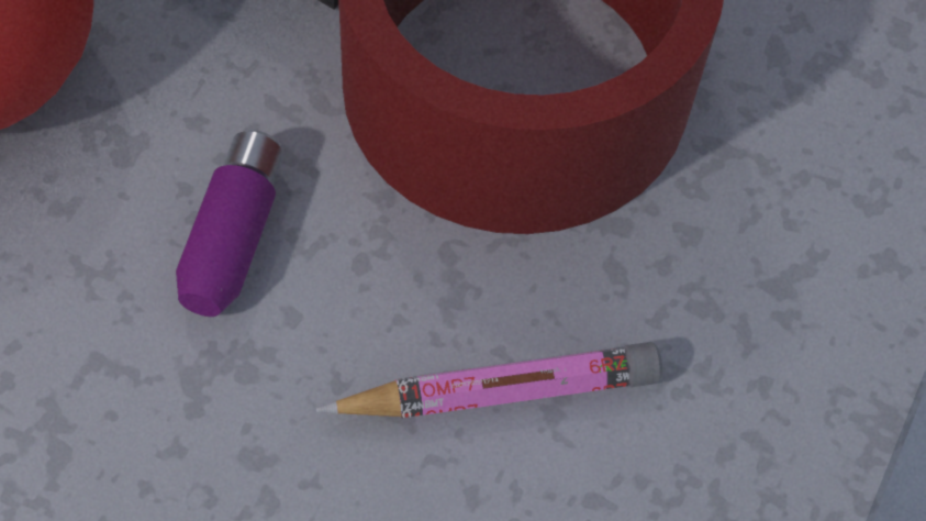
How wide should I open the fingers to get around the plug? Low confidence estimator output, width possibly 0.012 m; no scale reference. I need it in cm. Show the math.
Distance ≈ 38.8 cm
Edges: (199, 211), (261, 234)
Size in pixels = √((261 - 199)² + (234 - 211)²) = 66 px
Focal length ≈ 1520 px
Physical size = distance · size in pixels / focal length = 38.8 · 66 / 1520 = 1.7 cm
